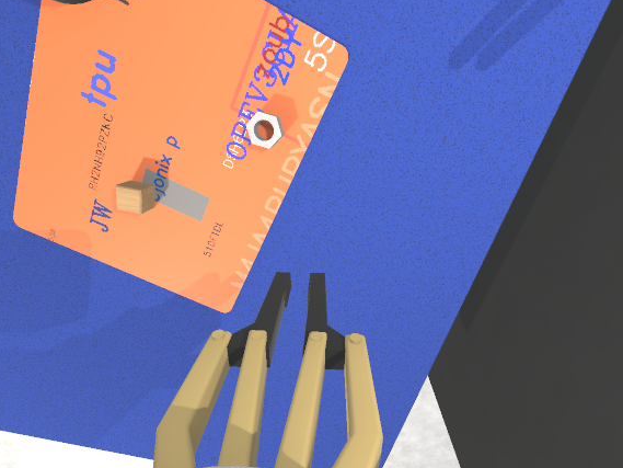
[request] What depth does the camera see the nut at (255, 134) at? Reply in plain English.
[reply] It's roughly 24 centimetres from the lens.
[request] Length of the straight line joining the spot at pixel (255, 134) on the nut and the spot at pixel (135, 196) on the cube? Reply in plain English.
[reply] I get 11.7 centimetres.
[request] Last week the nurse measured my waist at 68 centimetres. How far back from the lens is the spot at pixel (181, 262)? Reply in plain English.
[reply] About 30.5 centimetres from the camera.
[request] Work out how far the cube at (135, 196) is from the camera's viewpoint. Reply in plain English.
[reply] Estimated at 25.8 centimetres.
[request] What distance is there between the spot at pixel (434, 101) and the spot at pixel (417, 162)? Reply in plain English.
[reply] Around 5 centimetres, point to point.
